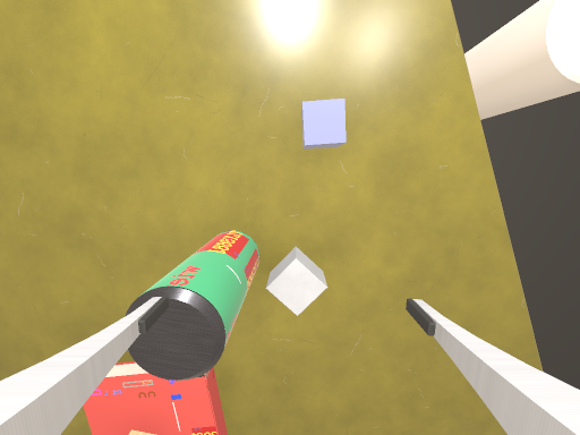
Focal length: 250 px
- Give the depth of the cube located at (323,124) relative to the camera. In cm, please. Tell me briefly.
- The range from the camera to the cube located at (323,124) is 20 cm.
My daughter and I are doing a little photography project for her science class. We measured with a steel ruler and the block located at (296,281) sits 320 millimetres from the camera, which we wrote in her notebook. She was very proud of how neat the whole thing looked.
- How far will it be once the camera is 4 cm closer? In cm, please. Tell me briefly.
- It works out to 28 cm.
